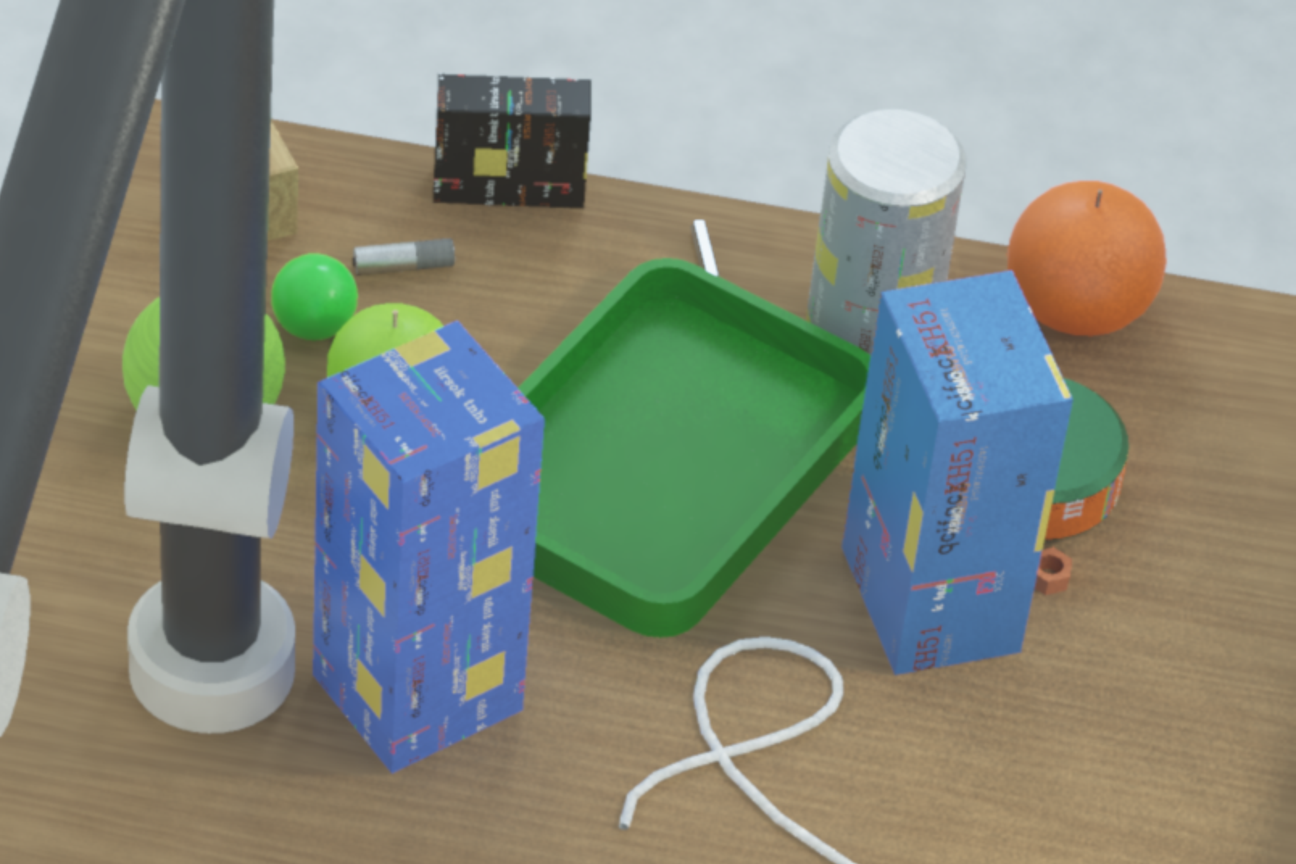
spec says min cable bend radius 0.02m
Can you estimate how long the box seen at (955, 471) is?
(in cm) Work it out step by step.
Distance from the camera ≈ 203.8 cm
Edge pixels: (927, 668), (987, 274)
Size in the image = √((987 - 927)² + (668 - 274)²) = 399 px
Focal length ≈ 4450 px
Physical size = distance from the camera · size in the image / focal length = 203.8 · 399 / 4450 = 18.3 cm
